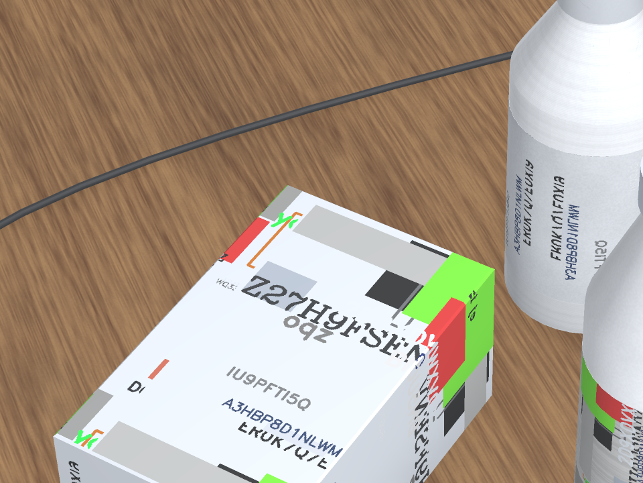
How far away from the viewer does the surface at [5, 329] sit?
916 mm
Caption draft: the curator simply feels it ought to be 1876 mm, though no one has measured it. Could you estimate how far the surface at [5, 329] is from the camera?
916 mm
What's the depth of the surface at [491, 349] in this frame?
867 mm
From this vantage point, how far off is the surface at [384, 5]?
1046 mm
